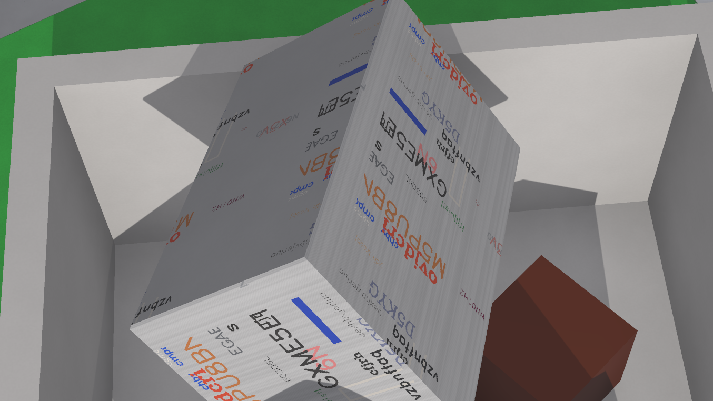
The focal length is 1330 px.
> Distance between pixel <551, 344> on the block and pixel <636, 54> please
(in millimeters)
About 112 millimetres
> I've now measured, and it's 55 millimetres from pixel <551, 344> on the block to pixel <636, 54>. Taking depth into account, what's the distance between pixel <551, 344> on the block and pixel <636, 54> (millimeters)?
55 millimetres
